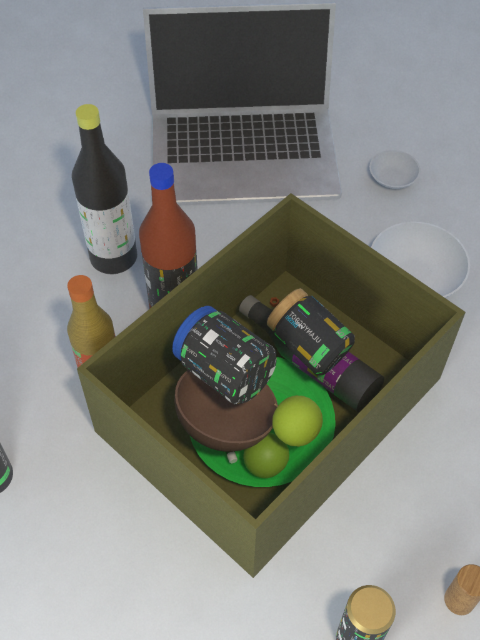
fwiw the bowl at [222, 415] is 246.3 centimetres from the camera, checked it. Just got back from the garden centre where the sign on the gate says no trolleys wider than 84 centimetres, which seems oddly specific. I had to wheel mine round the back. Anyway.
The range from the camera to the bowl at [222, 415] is 246.3 centimetres.
